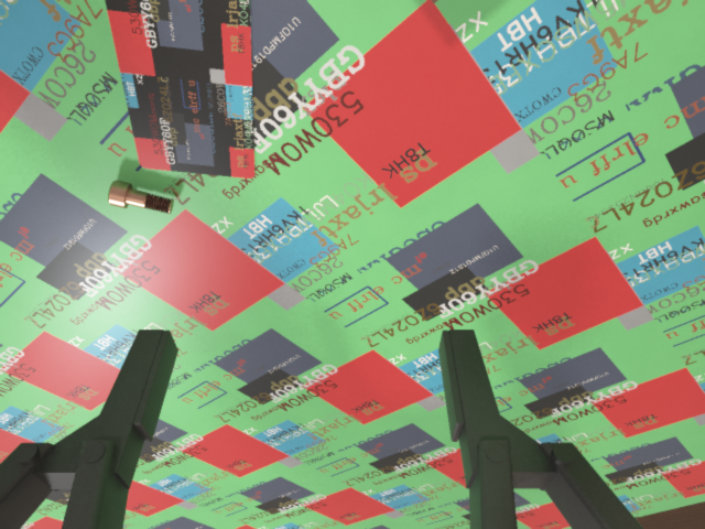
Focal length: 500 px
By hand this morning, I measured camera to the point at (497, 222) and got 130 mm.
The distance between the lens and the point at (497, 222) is 130 mm.
